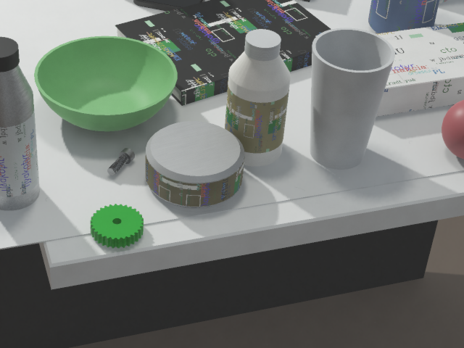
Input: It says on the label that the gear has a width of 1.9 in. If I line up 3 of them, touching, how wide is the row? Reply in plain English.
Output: That comes to 5.7 in.
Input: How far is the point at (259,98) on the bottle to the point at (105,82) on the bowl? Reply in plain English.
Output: 8.7 in
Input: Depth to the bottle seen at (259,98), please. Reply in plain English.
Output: The depth is 39.6 in.
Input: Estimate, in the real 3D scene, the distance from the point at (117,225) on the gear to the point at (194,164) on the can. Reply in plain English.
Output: Straight line: 3.8 in.
